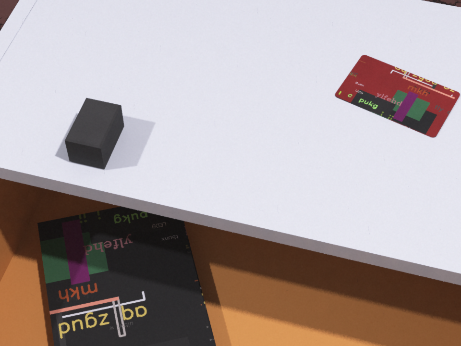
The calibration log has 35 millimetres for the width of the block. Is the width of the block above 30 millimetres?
yes

